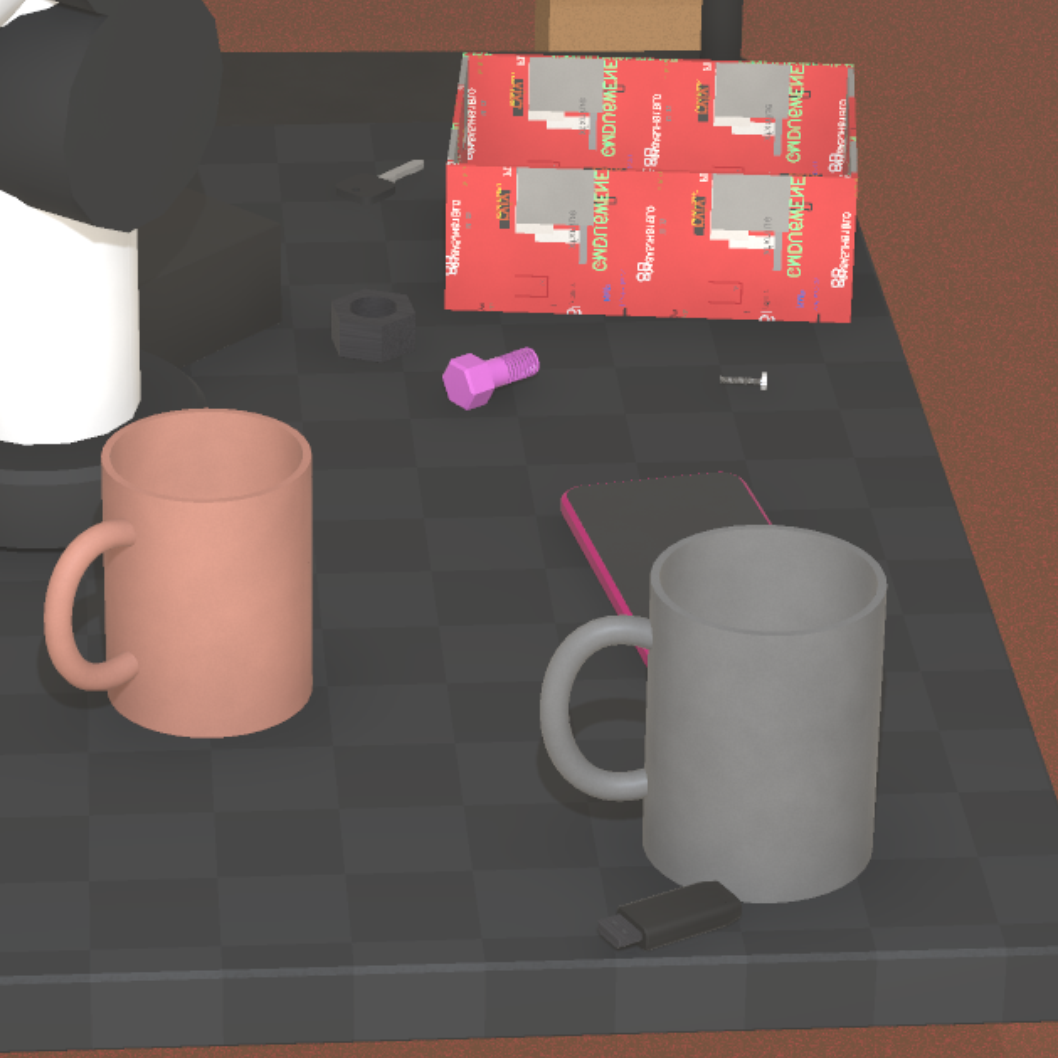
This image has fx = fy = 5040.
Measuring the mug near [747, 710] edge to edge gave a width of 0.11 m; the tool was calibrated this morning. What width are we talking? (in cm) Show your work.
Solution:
True size ≈ 11.0 cm, as given
No estimate is needed, so the answer is 11.0 cm.
